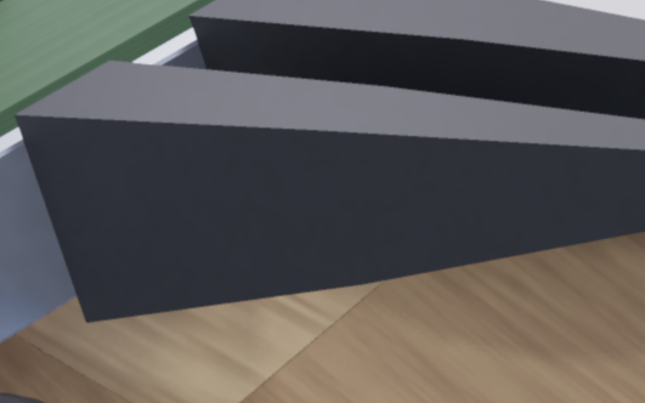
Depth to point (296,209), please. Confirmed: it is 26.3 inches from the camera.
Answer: 26.3 inches.
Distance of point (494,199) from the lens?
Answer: 25.5 inches.
